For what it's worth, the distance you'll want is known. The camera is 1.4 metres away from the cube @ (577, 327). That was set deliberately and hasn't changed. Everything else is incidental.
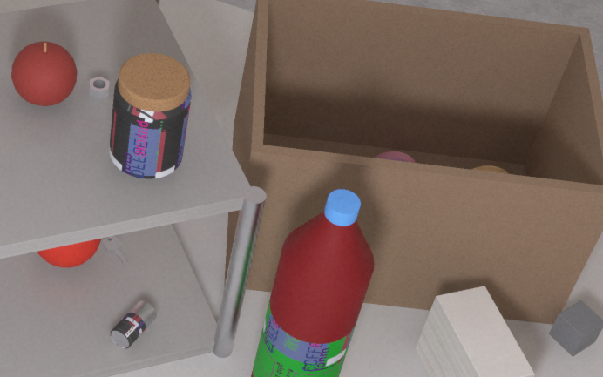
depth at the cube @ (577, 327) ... 1.4 metres
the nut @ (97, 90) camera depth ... 1.23 metres
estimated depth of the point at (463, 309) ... 1.32 metres
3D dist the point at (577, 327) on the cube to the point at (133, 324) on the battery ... 0.44 metres
